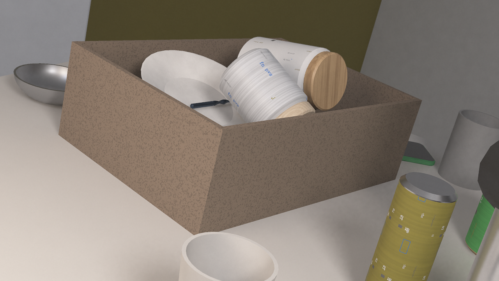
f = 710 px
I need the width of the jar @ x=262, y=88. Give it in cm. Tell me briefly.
Something like 7.1 centimetres.
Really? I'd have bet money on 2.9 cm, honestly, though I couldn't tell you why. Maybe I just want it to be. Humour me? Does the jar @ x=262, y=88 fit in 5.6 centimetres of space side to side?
No
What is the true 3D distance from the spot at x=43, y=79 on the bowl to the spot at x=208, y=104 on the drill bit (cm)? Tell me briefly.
28.9 centimetres
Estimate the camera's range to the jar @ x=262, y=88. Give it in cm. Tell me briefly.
About 77.7 centimetres.
